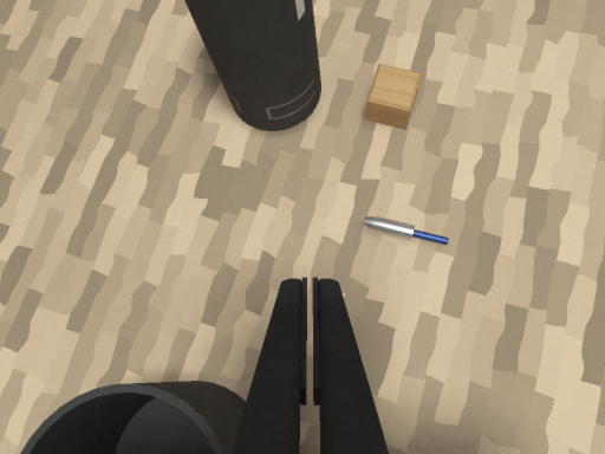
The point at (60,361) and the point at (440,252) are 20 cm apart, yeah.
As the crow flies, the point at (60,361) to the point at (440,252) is 20 cm.
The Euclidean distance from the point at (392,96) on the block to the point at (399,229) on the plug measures 6.8 cm.
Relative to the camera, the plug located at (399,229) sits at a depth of 24.9 cm.
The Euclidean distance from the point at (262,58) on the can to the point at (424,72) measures 11.1 cm.
